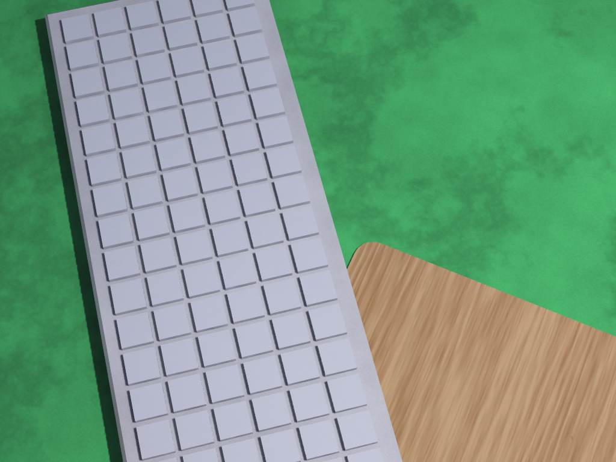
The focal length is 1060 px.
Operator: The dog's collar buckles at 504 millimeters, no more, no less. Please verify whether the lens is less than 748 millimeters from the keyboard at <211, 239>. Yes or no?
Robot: Yes.
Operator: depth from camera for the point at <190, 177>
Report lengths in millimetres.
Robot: Approximately 566 millimeters.
